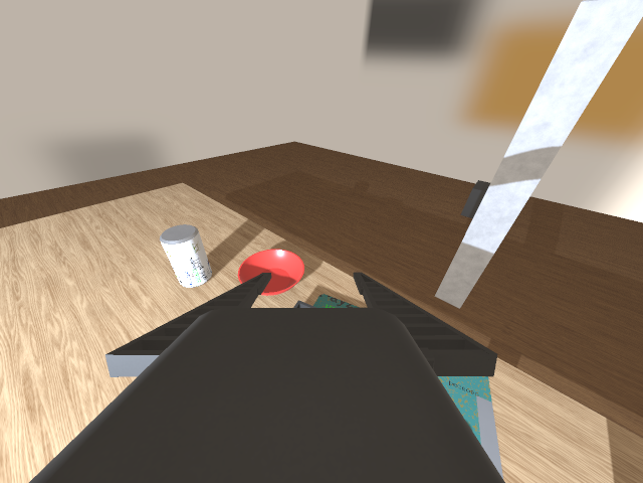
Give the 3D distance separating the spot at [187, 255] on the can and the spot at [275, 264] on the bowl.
0.185 metres
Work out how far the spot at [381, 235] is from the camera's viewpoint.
2.377 metres
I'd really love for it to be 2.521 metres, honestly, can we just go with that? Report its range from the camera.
2.377 metres
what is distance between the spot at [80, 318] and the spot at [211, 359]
0.565 metres
